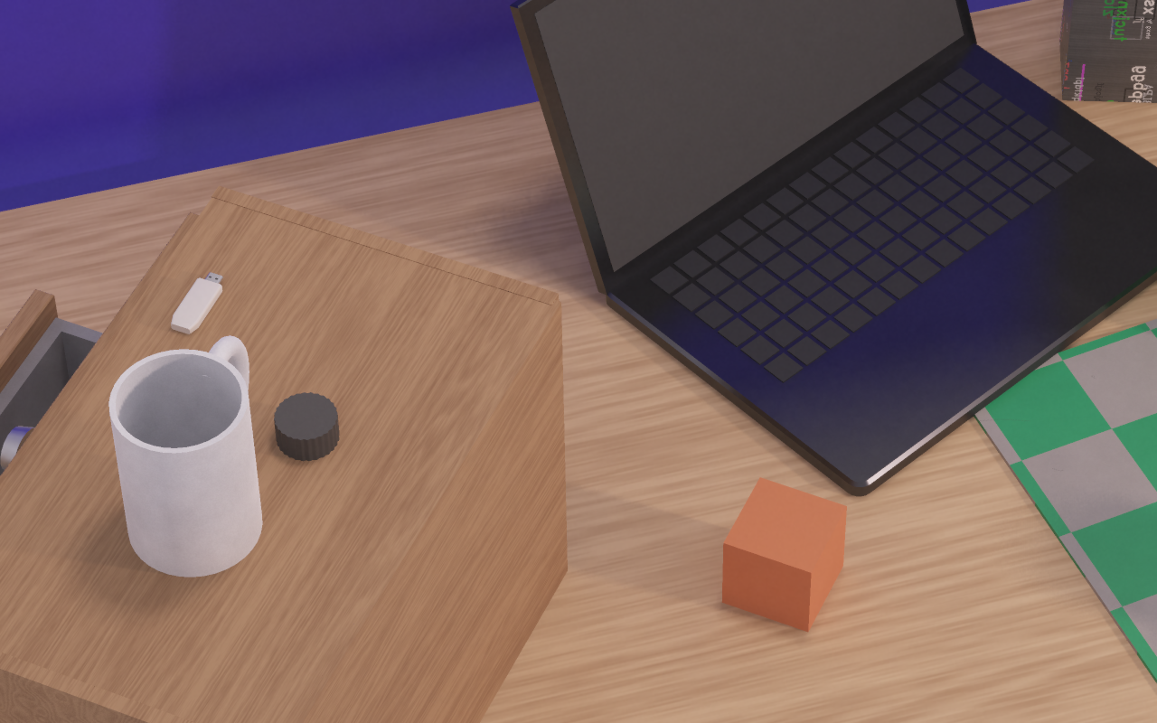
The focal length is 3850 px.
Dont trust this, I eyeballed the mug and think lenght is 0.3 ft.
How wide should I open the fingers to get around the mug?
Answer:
roughly 0.2 ft
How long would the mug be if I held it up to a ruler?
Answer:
roughly 0.4 ft
